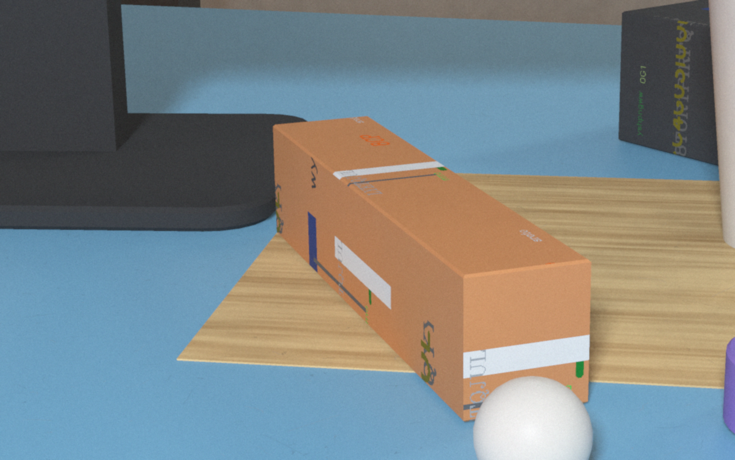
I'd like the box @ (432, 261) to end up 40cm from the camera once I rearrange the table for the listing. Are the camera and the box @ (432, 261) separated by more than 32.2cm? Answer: yes
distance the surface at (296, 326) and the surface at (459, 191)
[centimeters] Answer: 7
